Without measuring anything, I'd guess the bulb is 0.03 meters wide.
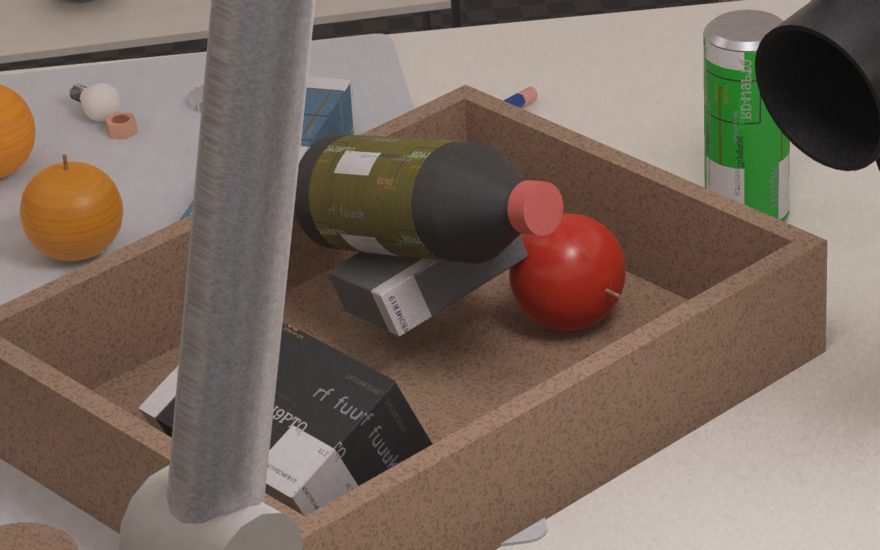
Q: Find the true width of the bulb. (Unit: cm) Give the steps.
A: Distance ≈ 207.9 cm
Opposite edges: (79, 102), (120, 102)
Apparent size = 120 − 79 = 41 px
Focal length ≈ 3070 px
Physical size = distance × apparent size ÷ focal length = 207.9 × 41 ÷ 3070 = 2.8 cm
